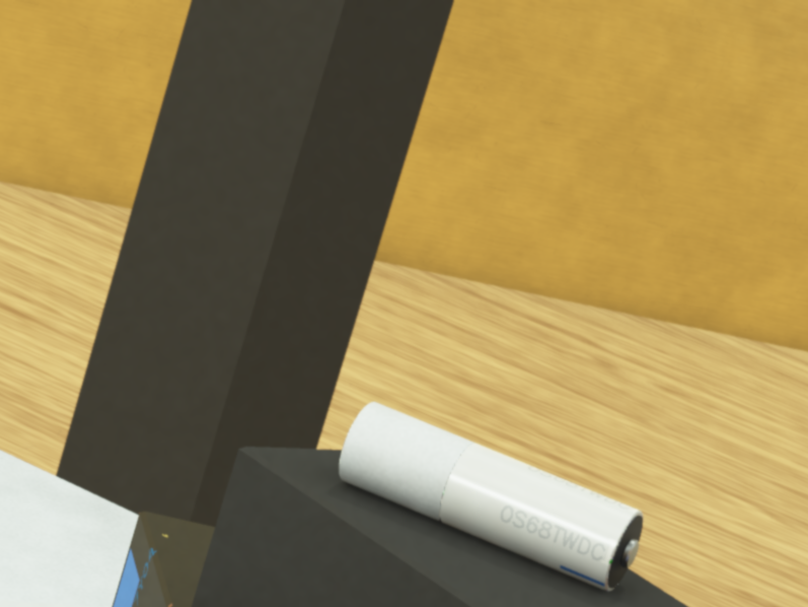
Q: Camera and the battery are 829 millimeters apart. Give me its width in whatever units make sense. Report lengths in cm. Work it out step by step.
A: Distance: about 82.9 cm (given)
Opposite edges: (475, 535), (507, 457)
Apparent span = sqrt((507 - 475)^2 + (535 - 457)^2) = 84 px
Focal length: about 3640 px
Real span = distance * apparent span / focal length = 82.9 * 84 / 3640 = 1.9 cm
